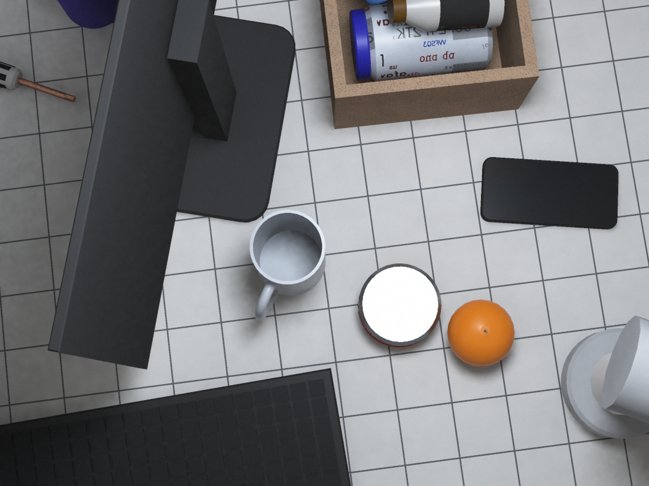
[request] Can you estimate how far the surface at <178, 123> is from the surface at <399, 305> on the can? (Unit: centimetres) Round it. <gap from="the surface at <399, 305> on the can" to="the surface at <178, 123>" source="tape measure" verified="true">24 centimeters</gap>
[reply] 24
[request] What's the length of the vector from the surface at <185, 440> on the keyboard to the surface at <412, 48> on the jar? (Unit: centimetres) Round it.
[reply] 38
